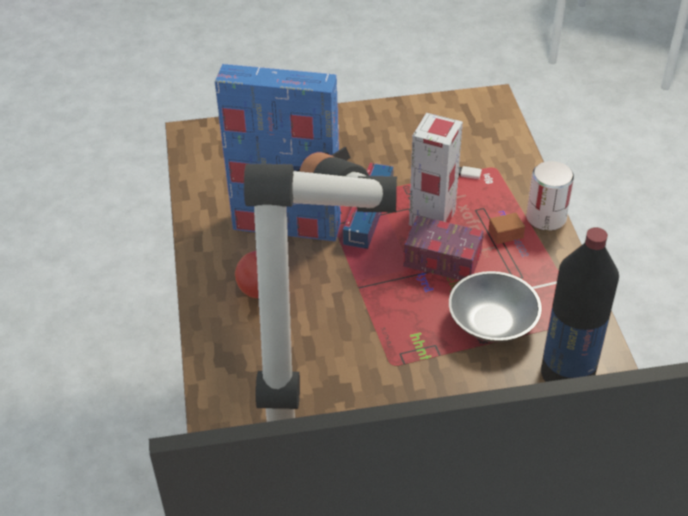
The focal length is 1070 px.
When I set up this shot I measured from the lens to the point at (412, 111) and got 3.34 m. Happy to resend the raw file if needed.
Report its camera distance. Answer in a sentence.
The camera is 3.34 m from the point at (412, 111).
